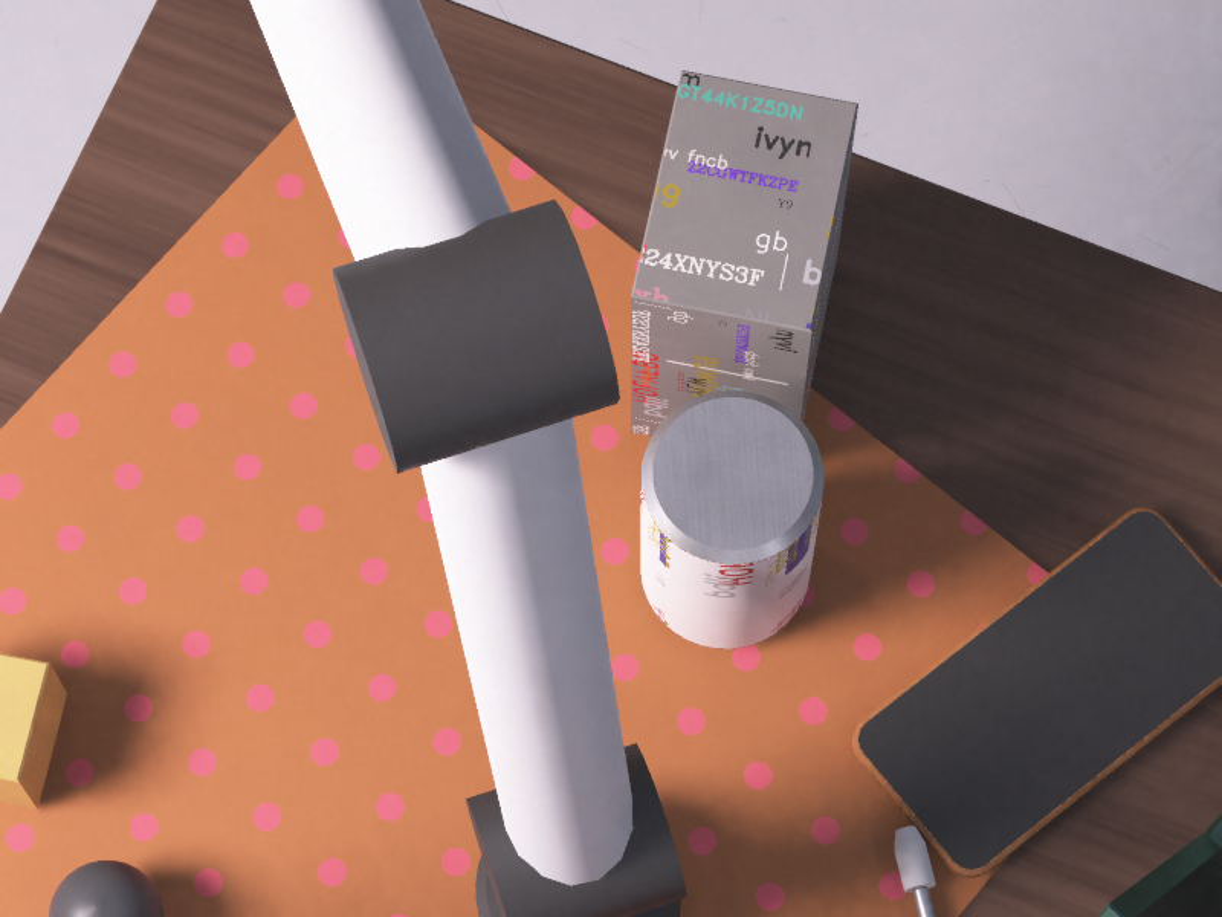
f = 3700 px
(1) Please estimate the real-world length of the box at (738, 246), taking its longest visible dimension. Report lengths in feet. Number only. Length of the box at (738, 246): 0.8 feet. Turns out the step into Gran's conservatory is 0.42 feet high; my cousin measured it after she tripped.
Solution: 0.8
